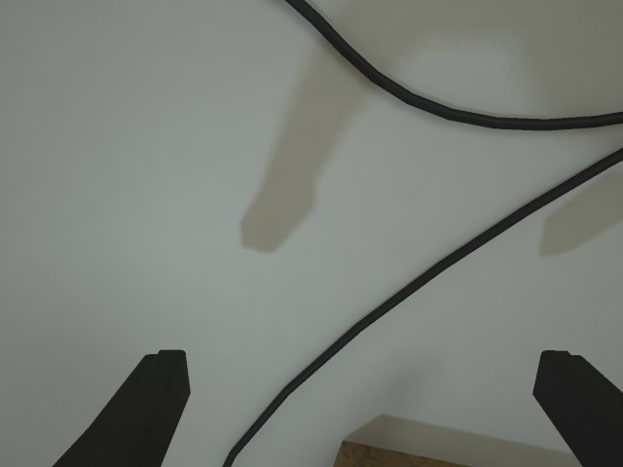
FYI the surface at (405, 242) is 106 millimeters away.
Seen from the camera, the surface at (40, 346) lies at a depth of 121 millimeters.
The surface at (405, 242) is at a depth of 106 millimeters.
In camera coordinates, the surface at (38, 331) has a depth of 119 millimeters.
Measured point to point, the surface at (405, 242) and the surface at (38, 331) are 106 millimeters apart.
